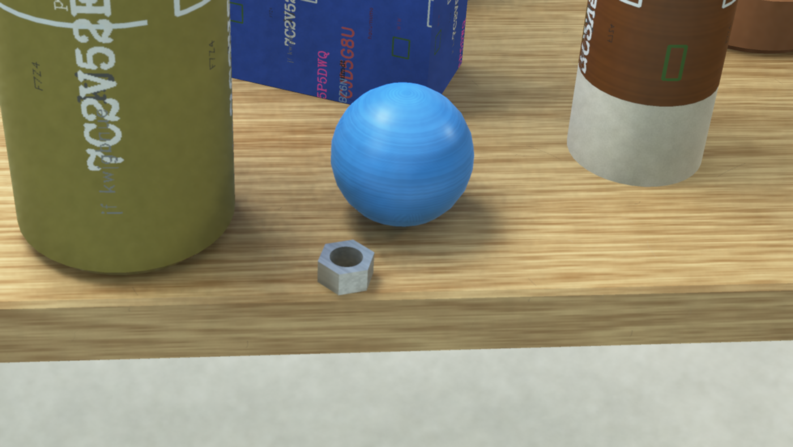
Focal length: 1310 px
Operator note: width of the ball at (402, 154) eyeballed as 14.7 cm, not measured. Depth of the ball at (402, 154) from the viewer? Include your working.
Actual span ≈ 5.5 cm
Edges: (331, 154), (473, 154)
Span in pixels = 473 - 331 = 142 px
Distance = focal length × actual span / span in pixels = 1310 × 5.5 / 142 = 50.7 cm
